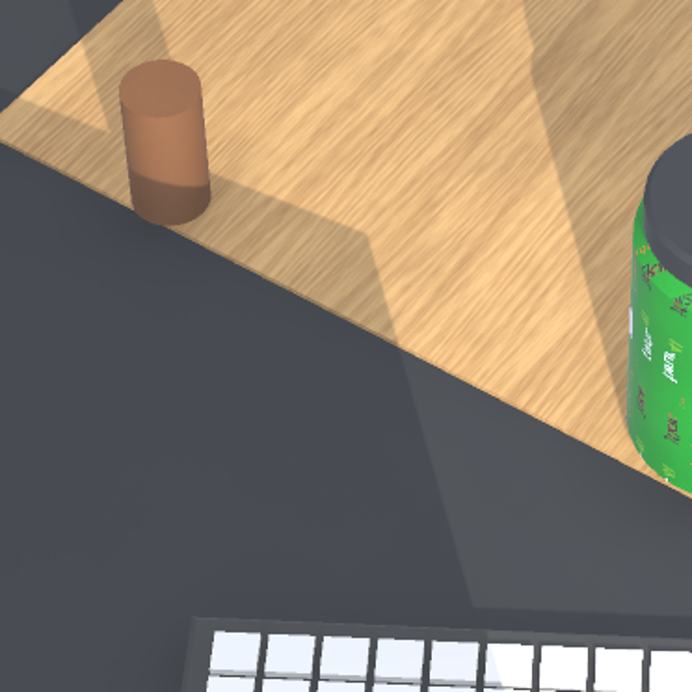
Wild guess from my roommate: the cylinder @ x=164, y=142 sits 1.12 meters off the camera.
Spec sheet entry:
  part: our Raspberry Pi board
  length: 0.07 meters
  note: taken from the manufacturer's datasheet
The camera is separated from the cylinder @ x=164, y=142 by 1.35 meters.
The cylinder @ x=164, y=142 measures 0.03 meters across.
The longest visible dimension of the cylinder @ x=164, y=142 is 0.07 meters.
